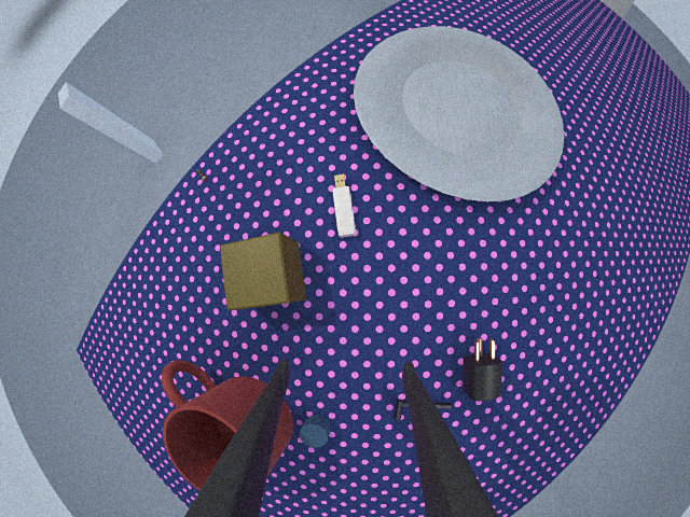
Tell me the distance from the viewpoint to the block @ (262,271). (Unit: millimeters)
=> 190
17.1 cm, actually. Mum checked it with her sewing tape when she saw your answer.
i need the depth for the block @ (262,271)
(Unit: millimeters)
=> 171
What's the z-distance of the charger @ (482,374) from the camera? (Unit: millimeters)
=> 158
